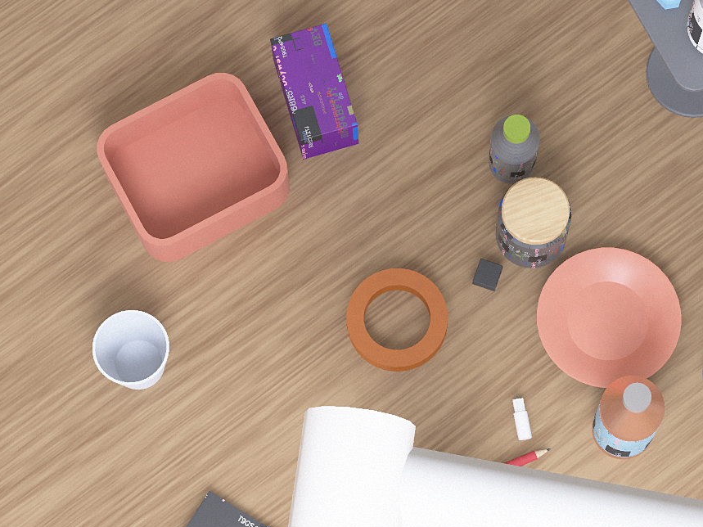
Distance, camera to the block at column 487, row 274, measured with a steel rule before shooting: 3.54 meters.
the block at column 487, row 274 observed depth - 3.54 meters
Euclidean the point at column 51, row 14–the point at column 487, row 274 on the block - 0.77 meters
